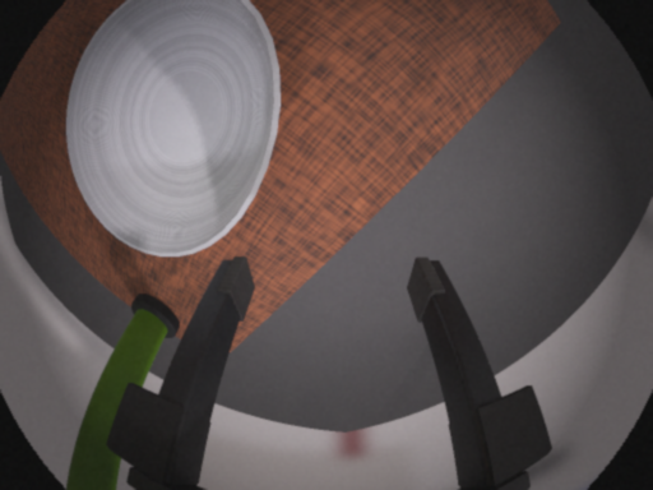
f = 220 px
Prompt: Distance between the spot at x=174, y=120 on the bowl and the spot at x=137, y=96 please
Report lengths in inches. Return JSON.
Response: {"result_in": 2}

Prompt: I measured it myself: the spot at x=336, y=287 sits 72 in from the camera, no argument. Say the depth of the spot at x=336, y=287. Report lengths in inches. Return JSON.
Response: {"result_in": 72}

